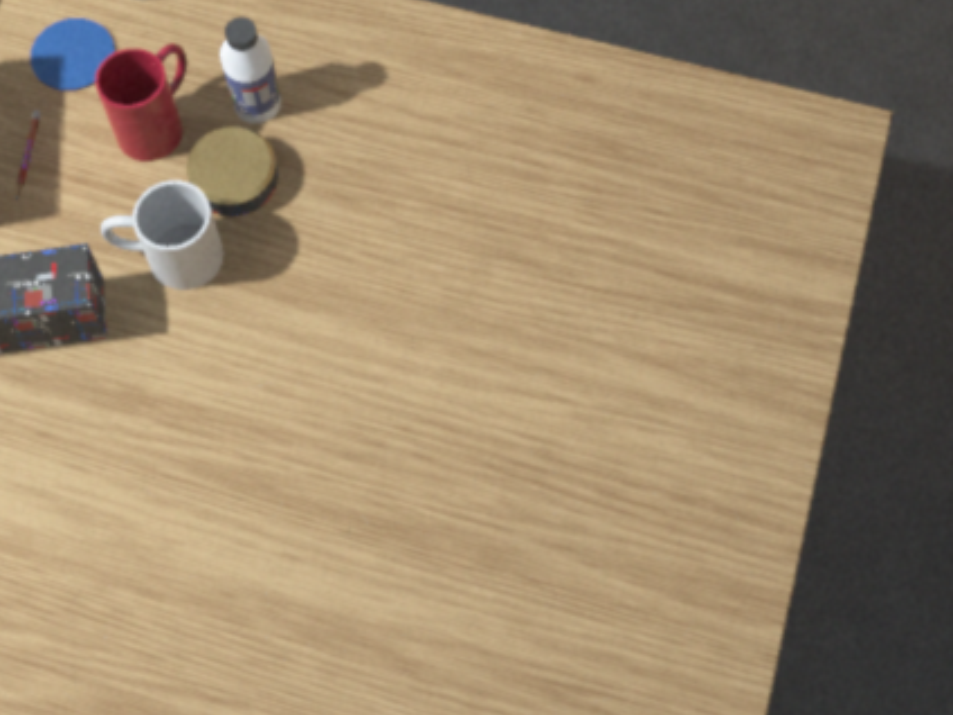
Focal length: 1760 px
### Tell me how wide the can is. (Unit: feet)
0.3

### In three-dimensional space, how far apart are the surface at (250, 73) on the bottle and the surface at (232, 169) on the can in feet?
0.3

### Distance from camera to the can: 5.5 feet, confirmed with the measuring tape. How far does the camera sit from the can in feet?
5.5

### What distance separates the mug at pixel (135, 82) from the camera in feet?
5.6

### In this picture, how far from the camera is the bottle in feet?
5.4

